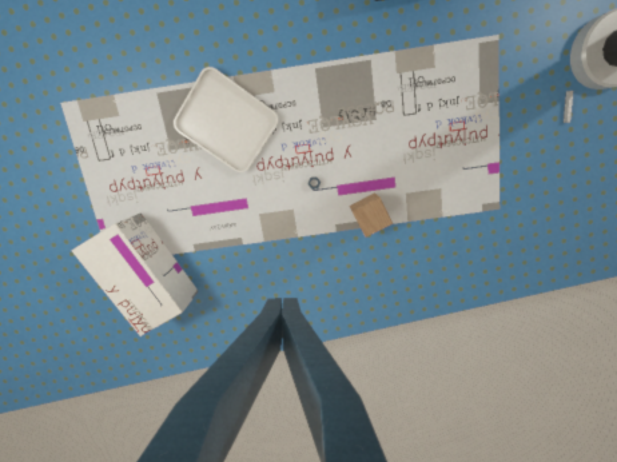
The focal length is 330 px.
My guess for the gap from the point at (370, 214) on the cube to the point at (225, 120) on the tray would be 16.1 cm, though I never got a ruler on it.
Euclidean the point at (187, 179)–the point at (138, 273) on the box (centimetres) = 13.9
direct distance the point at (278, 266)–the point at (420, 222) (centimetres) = 21.7
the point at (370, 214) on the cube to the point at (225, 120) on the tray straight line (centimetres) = 22.9
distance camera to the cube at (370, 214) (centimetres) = 42.7
